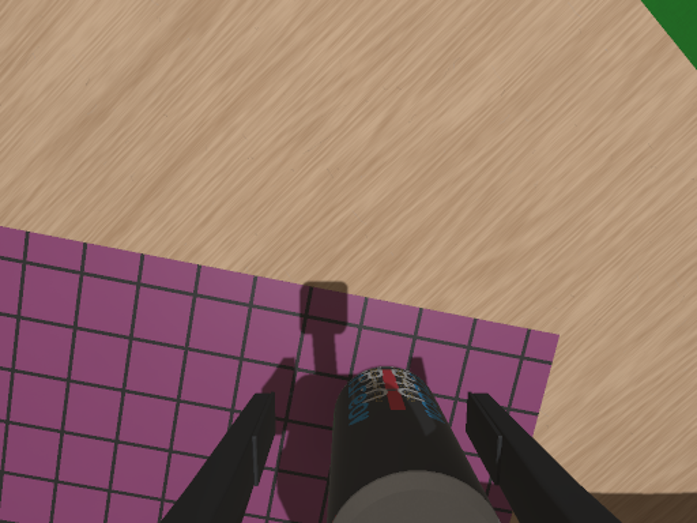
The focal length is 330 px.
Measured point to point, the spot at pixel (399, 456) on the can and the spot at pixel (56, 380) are 24.8 cm apart.
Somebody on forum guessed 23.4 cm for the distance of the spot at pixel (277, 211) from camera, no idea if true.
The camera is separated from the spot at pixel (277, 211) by 22.7 cm.
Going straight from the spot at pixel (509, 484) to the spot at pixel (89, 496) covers 29.8 cm.
